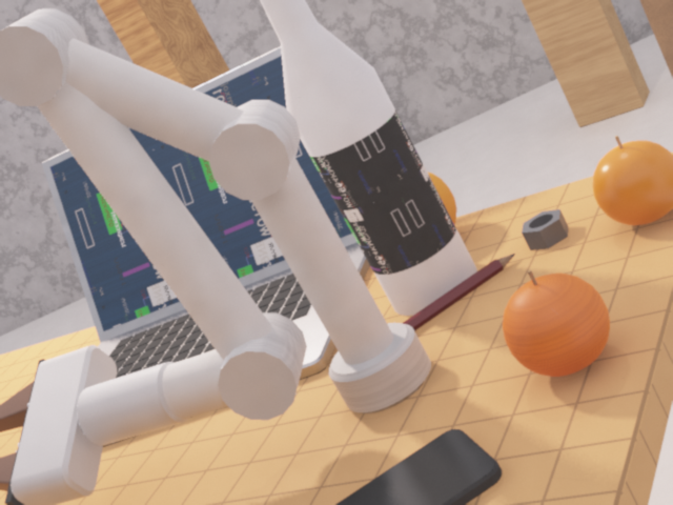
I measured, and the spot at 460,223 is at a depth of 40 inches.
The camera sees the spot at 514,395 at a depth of 27.6 inches.
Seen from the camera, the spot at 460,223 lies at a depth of 40 inches.
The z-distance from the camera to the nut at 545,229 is 34.1 inches.
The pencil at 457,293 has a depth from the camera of 34 inches.
